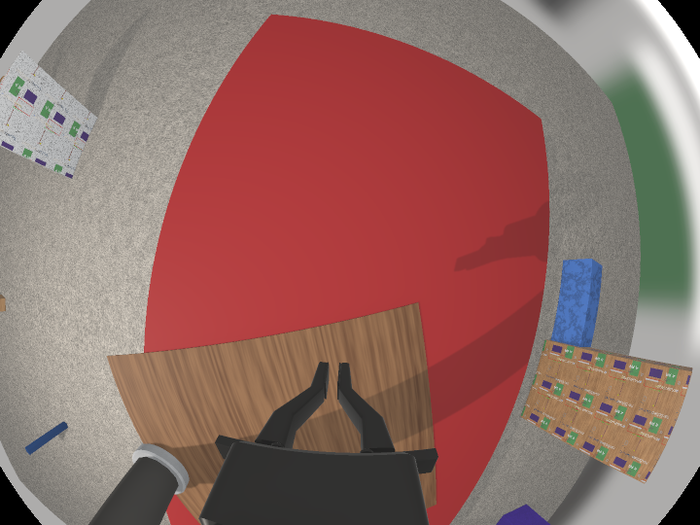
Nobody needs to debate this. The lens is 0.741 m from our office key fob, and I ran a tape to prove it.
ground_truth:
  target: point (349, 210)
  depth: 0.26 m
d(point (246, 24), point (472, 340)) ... 2.035 m
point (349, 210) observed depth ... 0.26 m
